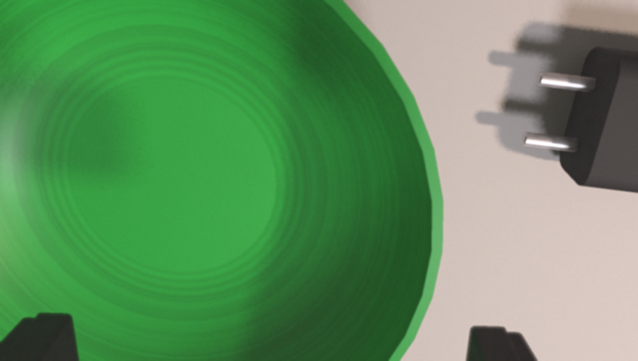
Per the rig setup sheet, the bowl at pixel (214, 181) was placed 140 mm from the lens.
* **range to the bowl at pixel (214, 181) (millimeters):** 140
